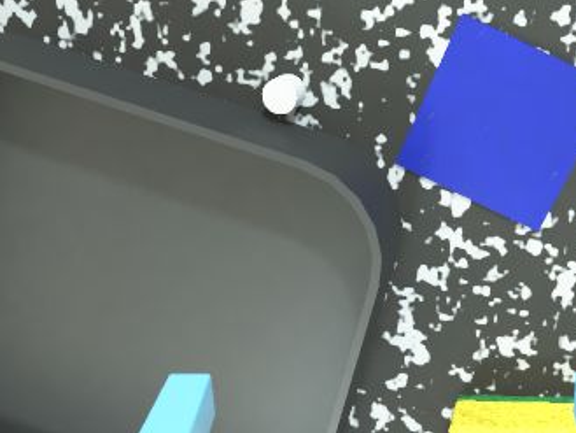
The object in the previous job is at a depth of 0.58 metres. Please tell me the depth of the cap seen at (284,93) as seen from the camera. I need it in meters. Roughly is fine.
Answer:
Approximately 0.45 metres.
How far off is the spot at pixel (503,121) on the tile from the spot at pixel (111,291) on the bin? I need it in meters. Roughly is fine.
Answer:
Estimated: 0.26 metres.
